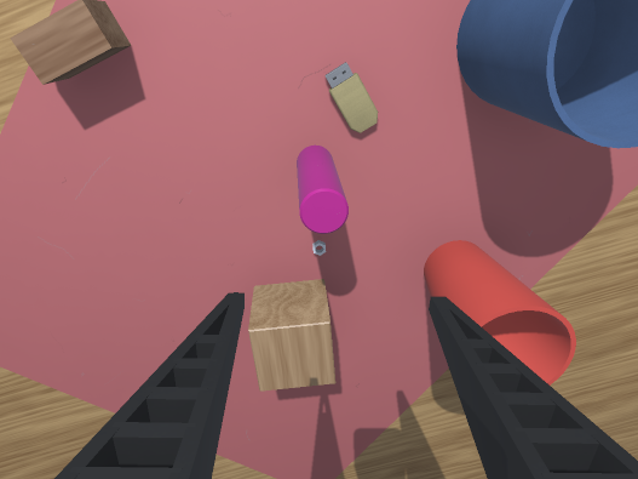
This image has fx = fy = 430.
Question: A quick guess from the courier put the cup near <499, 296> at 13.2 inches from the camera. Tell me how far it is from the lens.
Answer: 10.1 inches.

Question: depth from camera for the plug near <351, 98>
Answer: 10.9 inches.

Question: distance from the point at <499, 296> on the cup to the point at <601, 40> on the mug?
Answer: 6.8 inches.

